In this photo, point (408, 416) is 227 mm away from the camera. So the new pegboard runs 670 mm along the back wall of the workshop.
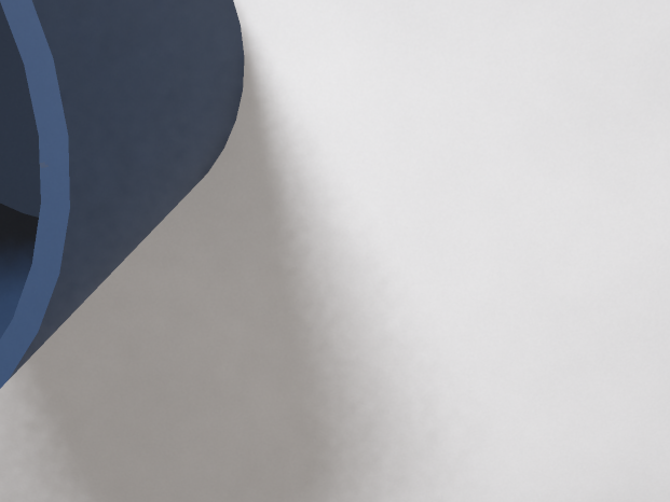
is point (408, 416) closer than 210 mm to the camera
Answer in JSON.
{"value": false}
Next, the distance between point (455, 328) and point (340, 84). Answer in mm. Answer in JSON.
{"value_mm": 76}
